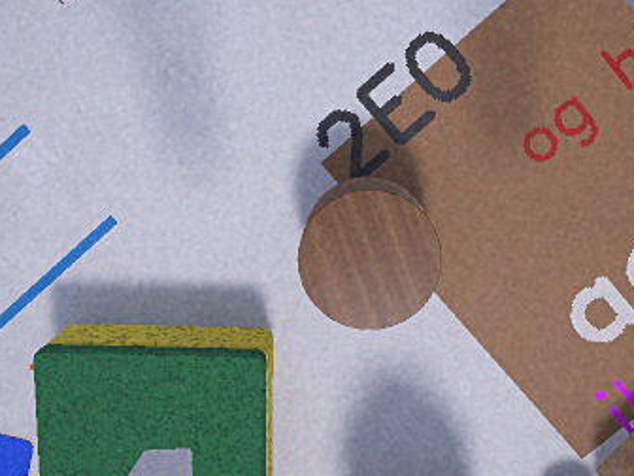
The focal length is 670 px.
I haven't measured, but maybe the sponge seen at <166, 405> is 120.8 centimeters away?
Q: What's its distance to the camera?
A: 21.3 centimeters.
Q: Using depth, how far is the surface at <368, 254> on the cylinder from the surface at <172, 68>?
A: 8.8 centimeters.
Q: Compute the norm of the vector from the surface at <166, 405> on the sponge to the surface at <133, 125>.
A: 9 centimeters.
